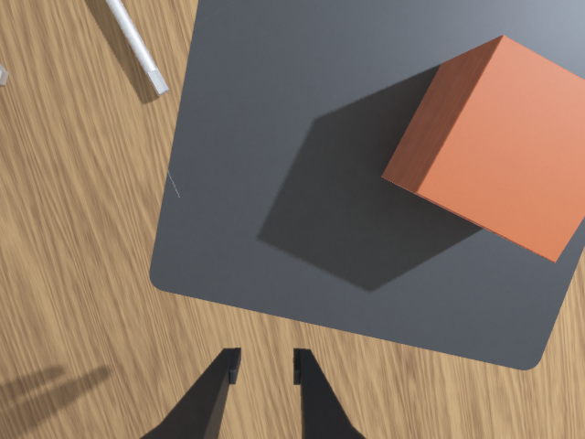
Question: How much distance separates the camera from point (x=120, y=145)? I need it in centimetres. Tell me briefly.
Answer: Roughly 20.1 cm from the viewpoint.

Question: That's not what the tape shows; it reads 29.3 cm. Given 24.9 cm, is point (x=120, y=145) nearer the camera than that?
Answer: no

